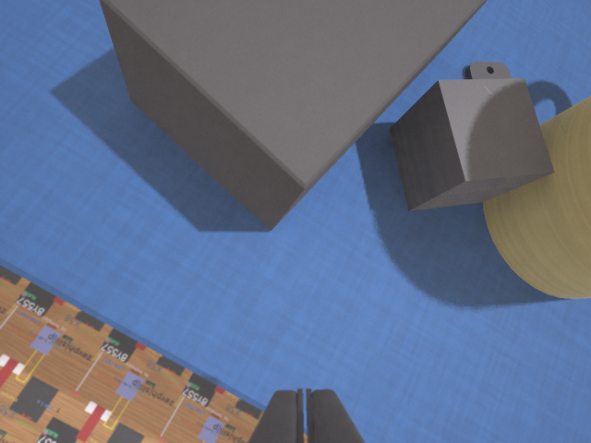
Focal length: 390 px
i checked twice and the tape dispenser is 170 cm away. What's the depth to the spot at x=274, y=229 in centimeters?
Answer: 14.4 cm.
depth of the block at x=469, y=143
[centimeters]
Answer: 12.8 cm.
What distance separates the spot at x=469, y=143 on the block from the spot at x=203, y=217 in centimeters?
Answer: 9.4 cm.
